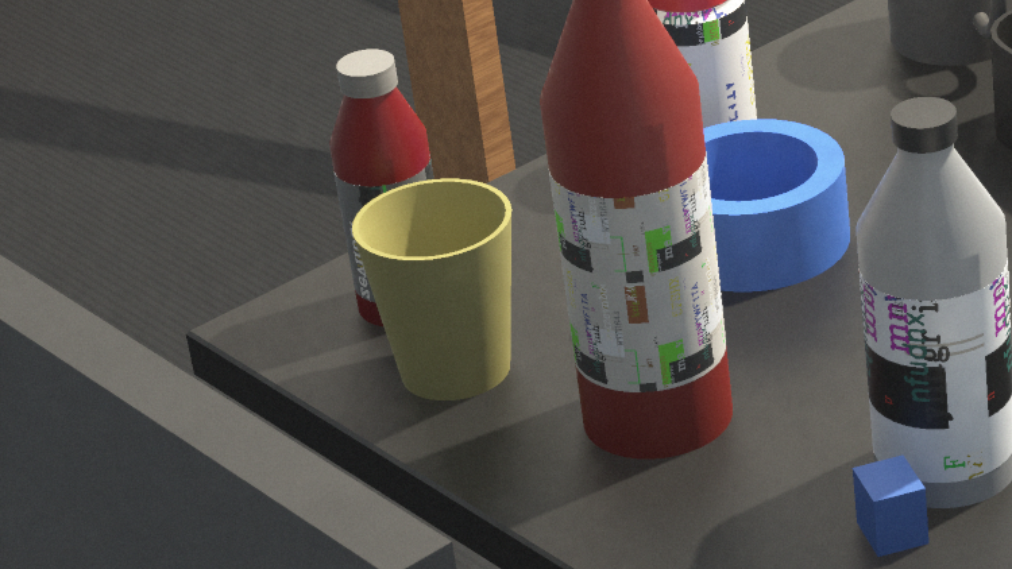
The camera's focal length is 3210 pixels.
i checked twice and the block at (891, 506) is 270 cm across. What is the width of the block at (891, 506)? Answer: That 270 cm doesn't fit this picture. I'd estimate 3 cm.
